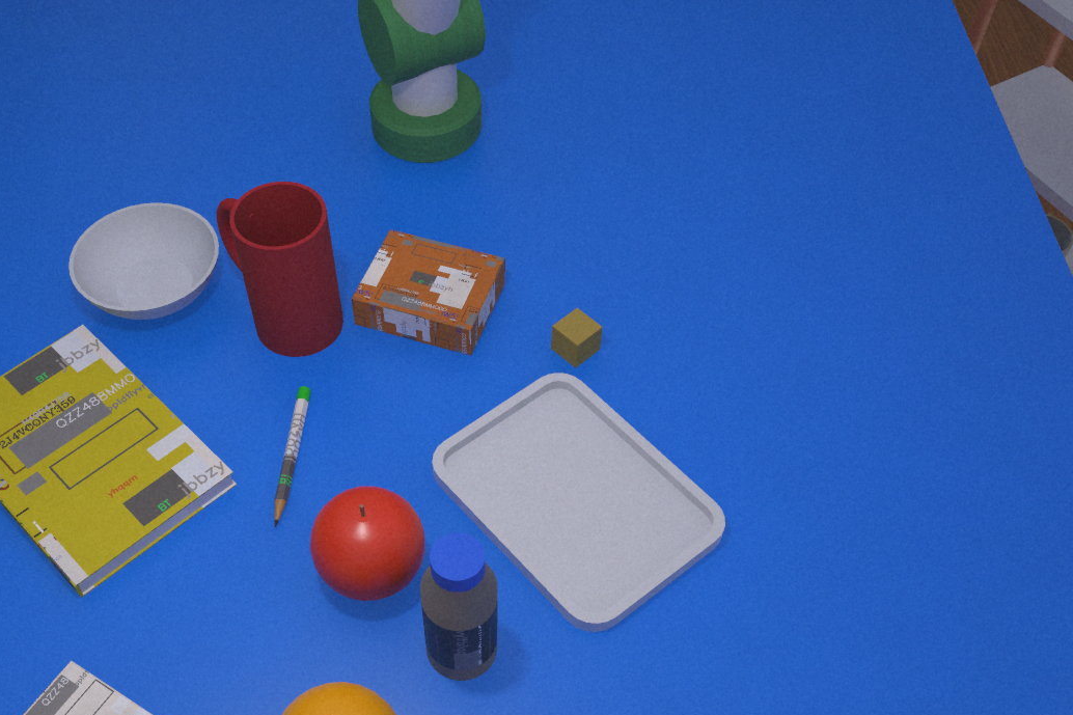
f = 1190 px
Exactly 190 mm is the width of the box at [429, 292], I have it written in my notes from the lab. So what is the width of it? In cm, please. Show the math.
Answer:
True span: about 19.0 cm (from the question)
No estimate is needed, so the answer is 19.0 cm.
